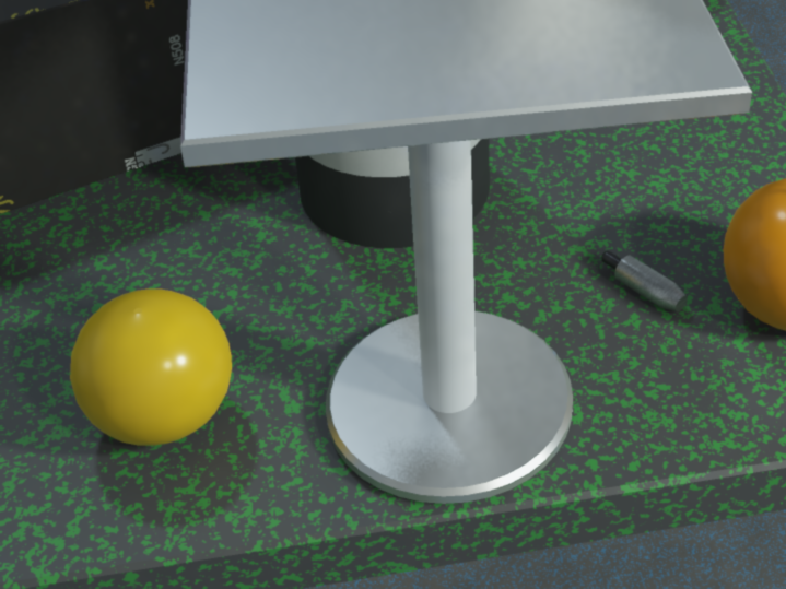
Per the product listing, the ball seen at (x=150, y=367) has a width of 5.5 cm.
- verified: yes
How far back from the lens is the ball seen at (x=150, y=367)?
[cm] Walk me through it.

True size ~ 5.5 cm (your figure)
Edge pixels: (93, 424), (208, 310)
Size in the image = sqrt((208 - 93)**2 + (424 - 310)**2) = 162 px
Focal length ~ 1300 px
Depth = focal length * true size / size in the image = 1300 * 5.5 / 162 = 44.1 cm
